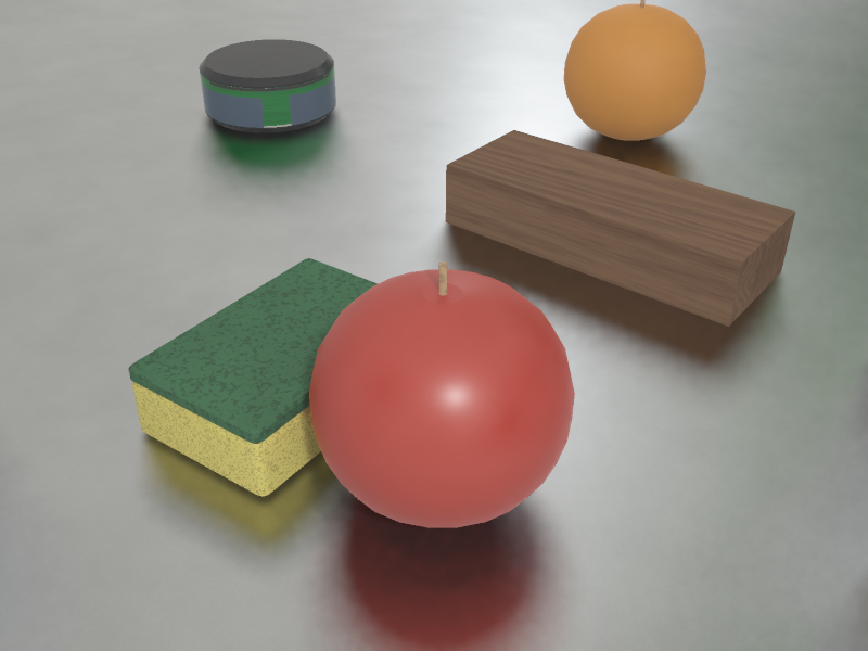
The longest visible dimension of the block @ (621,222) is 166 millimetres.
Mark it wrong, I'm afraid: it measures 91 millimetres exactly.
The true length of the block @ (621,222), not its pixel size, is 91 millimetres.
